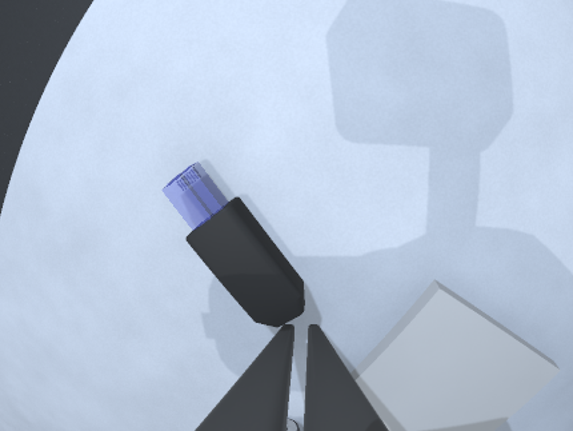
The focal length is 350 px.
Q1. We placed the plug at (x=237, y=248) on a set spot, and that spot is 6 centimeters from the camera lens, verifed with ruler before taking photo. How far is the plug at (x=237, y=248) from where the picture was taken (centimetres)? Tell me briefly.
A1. The camera depth at the plug at (x=237, y=248) is 6 centimeters.

